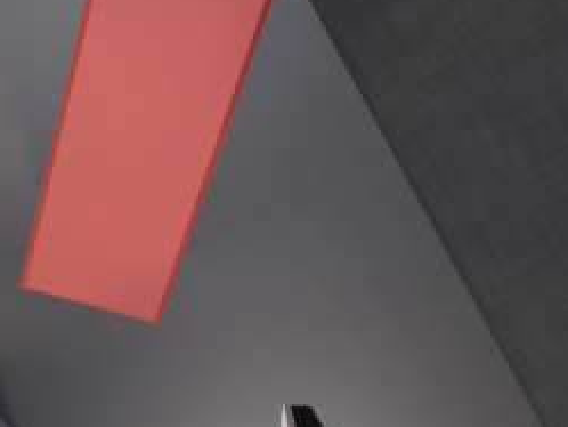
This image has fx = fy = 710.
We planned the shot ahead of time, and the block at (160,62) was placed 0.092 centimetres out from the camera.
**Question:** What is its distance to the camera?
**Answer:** 0.092 centimetres can't be right. It looks like about 12.9 centimetres.

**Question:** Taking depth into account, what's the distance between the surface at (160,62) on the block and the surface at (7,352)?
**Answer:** approx. 10.3 centimetres

